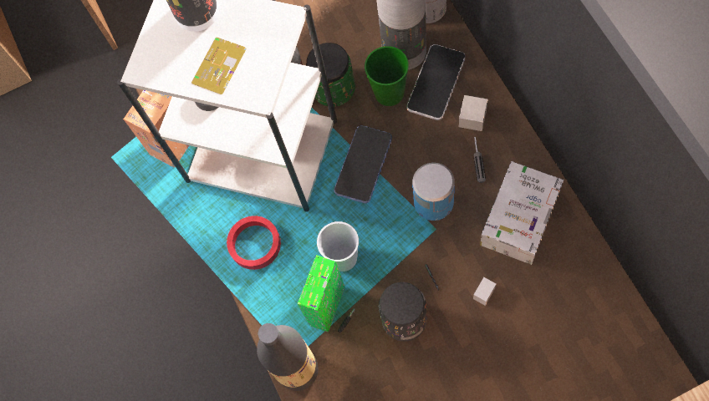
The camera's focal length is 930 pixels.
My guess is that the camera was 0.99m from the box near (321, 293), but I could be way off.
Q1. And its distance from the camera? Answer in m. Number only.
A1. 1.52

